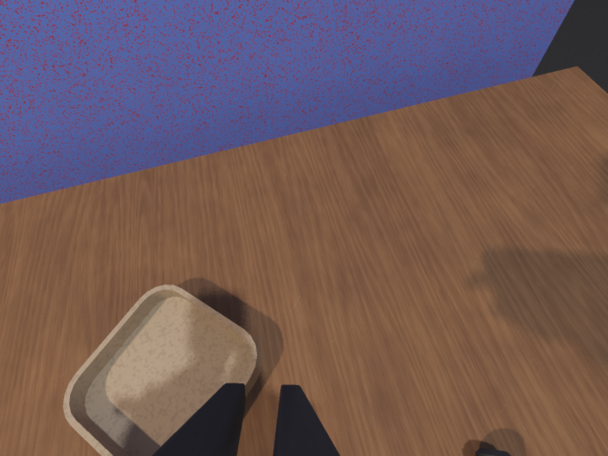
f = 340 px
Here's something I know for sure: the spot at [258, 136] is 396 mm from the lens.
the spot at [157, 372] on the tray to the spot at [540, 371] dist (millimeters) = 245
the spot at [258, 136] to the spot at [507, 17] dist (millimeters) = 283
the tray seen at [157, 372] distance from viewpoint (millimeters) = 228
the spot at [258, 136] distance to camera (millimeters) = 396
